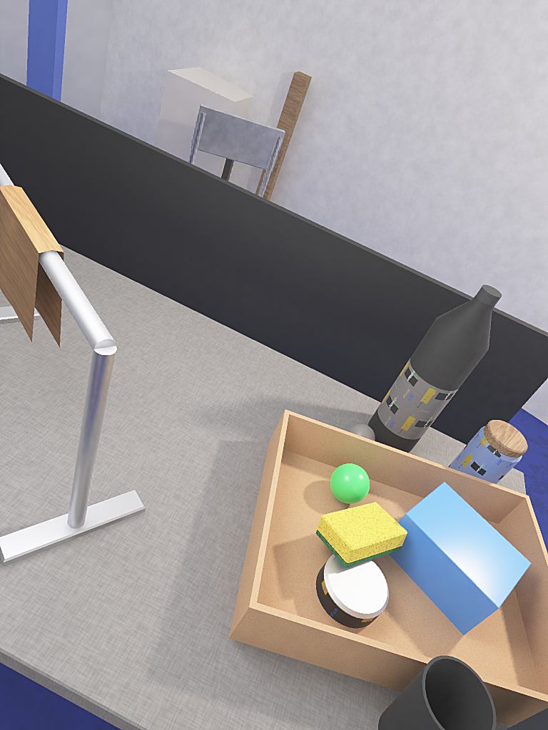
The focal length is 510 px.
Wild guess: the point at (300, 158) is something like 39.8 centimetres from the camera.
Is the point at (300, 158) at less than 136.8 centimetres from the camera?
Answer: no
